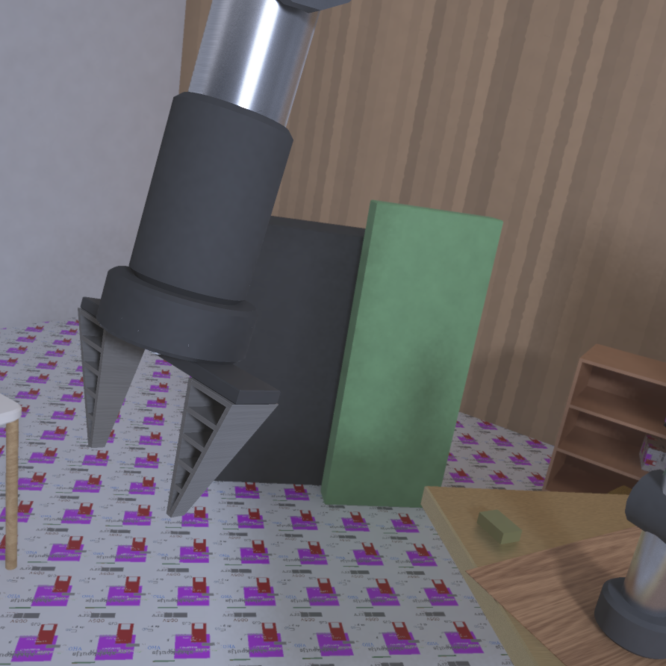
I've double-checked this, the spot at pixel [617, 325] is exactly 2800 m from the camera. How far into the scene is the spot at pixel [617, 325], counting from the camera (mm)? That 2800 m doesn't fit this picture. I'd estimate 2799 mm.
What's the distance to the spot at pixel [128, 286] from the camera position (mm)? 253 mm.
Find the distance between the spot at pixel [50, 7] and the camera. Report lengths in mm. 3136 mm.
